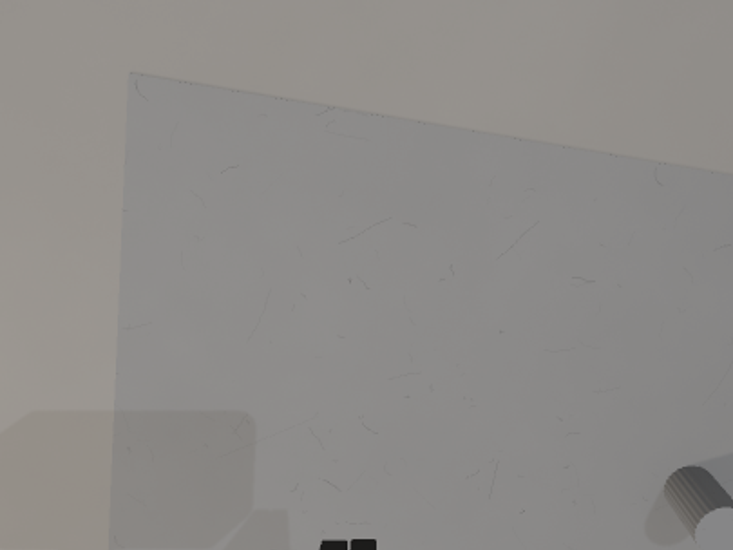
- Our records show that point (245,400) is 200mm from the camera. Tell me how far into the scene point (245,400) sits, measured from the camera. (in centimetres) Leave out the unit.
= 20
